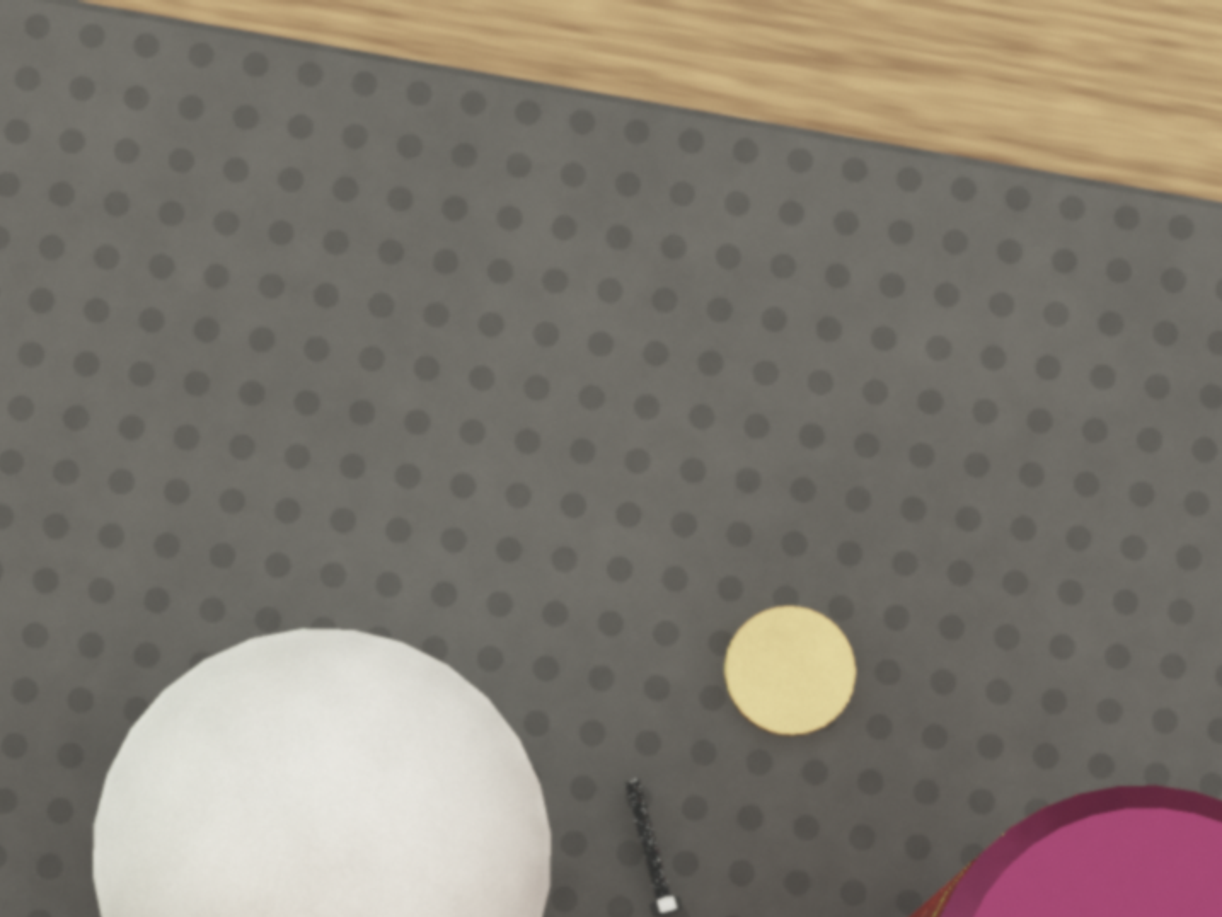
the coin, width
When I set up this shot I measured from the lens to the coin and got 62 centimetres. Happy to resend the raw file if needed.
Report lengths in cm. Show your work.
Depth ≈ 62.0 cm (from the question)
Edges: (737, 635), (843, 706)
Apparent size = √((843 − 737)² + (706 − 635)²) = 128 px
Focal length ≈ 5010 px
True size = depth × apparent size / focal length = 62.0 × 128 / 5010 = 1.6 cm
